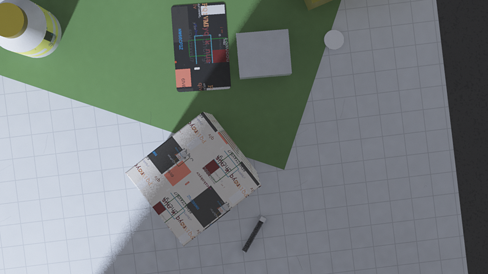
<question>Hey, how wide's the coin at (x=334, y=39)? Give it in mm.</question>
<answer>approximately 20 mm</answer>
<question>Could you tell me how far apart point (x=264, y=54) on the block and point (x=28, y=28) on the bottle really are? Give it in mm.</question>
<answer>approximately 218 mm</answer>
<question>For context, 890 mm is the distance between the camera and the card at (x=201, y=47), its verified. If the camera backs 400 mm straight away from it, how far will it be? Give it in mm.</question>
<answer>1290 mm</answer>
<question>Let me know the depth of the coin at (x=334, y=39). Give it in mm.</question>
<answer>approximately 889 mm</answer>
